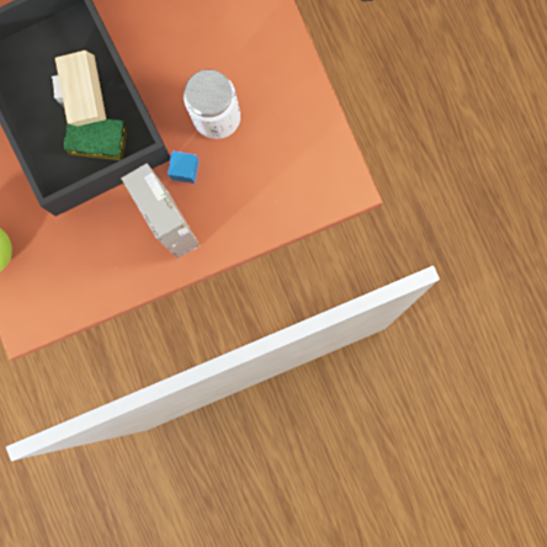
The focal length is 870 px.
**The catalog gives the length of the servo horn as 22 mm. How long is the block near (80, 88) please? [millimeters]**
104

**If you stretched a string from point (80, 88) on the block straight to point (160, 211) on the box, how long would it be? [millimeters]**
266

